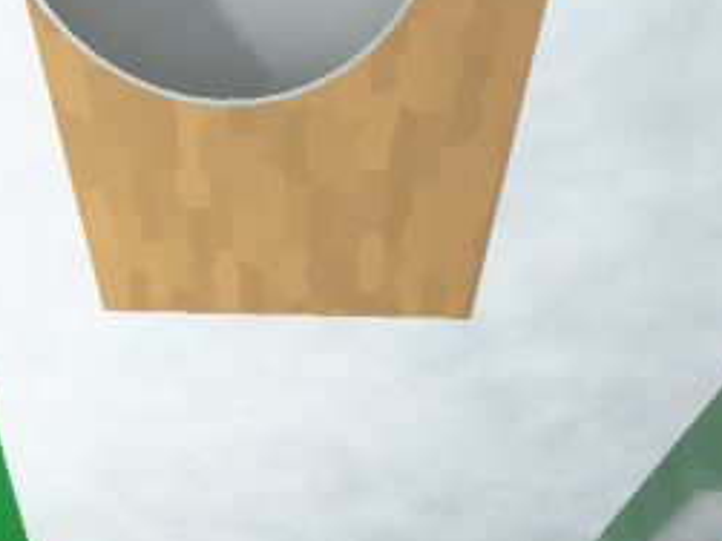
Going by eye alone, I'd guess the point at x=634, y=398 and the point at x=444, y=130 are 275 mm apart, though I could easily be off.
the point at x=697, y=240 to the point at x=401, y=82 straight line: 213 mm.
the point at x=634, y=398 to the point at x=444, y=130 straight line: 287 mm.
